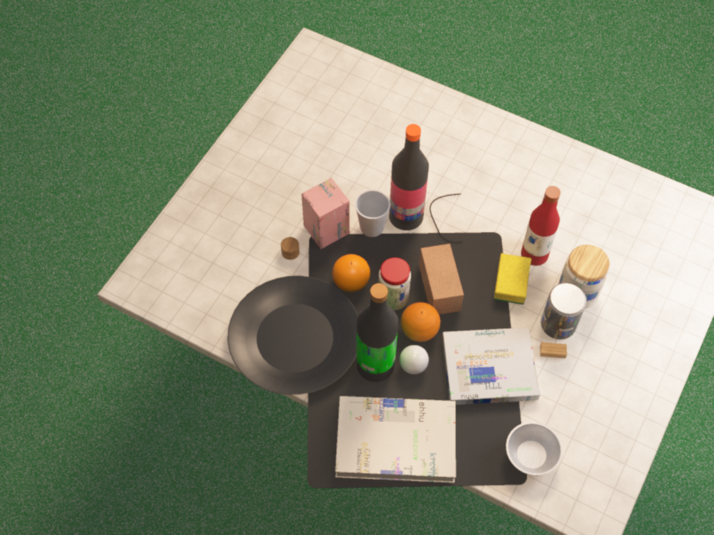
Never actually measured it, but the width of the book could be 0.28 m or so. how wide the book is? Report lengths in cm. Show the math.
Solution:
Depth ≈ 196.0 cm
Endpoints: (395, 479), (398, 398)
Apparent span = sqrt((398 - 395)^2 + (479 - 398)^2) = 81 px
Focal length ≈ 1030 px
Actual span = depth * apparent span / focal length = 196.0 * 81 / 1030 = 15.4 cm
